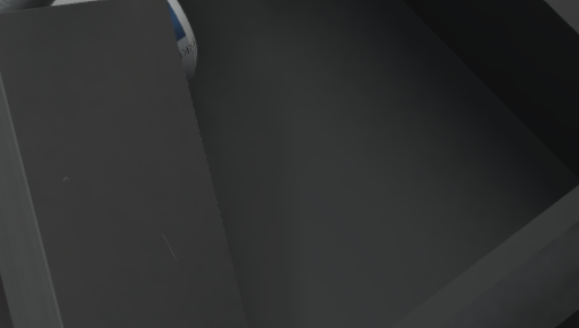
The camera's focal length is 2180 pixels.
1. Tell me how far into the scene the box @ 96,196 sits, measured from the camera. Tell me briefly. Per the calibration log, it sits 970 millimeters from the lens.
The z-distance from the camera to the box @ 96,196 is 970 millimeters.
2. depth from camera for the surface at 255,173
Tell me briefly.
The camera sees the surface at 255,173 at a depth of 1112 millimeters.
